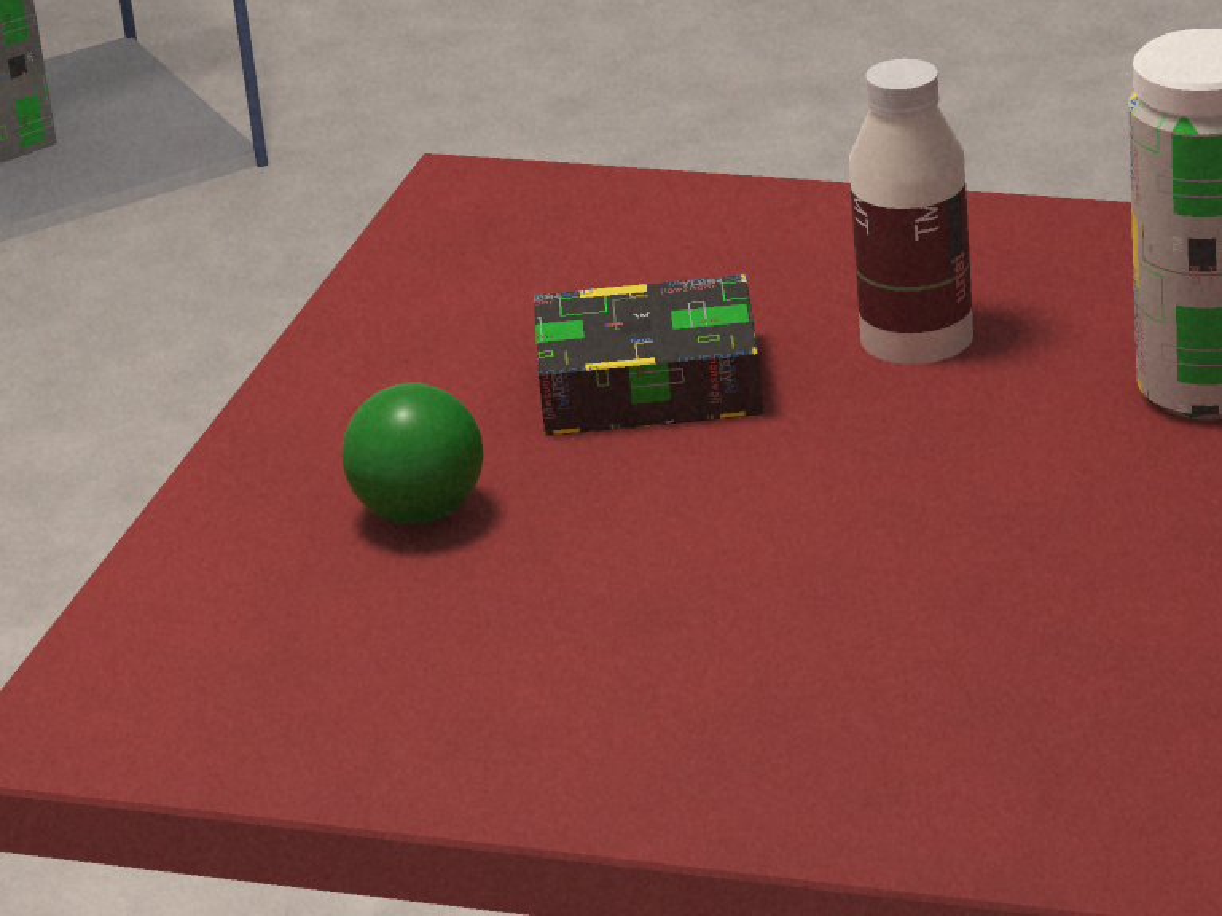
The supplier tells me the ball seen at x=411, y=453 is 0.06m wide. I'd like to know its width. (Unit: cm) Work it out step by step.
True span ~ 6.0 cm, as given
So the width is 6.0 cm.
